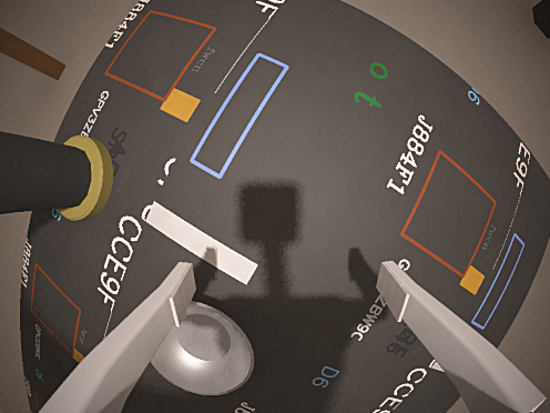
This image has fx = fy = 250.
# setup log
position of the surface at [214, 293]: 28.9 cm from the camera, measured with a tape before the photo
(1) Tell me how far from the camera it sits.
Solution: 28.9 cm.
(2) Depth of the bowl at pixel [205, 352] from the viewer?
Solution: 28.7 cm.
